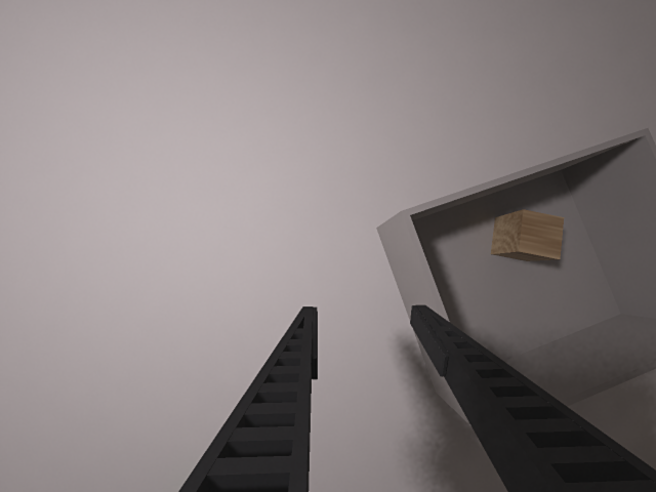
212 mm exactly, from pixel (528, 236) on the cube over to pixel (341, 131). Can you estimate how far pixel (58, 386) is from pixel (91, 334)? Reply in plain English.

It comes to 55 mm.

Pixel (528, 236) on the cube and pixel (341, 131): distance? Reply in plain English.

212 mm

